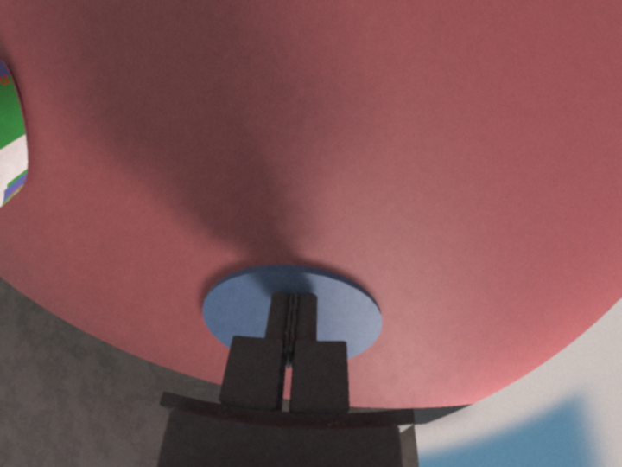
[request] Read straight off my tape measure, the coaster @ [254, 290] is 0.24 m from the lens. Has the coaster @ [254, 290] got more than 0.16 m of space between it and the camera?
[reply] yes
